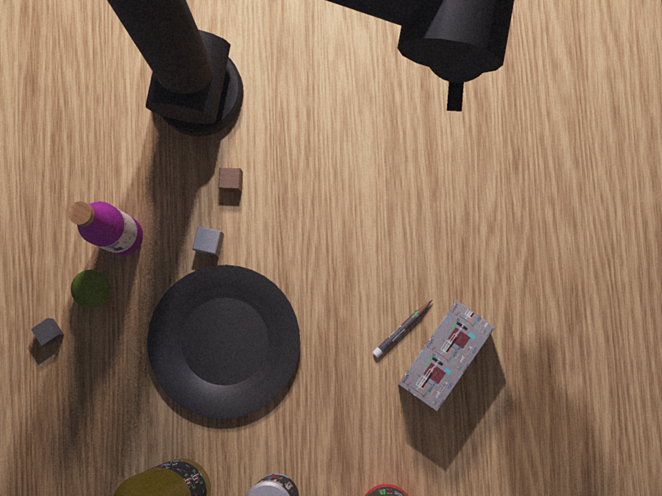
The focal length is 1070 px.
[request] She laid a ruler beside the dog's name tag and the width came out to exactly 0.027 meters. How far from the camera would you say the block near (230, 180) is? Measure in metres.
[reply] 1.57 meters
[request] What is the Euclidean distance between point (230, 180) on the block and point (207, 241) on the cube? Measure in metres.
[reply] 0.1 meters
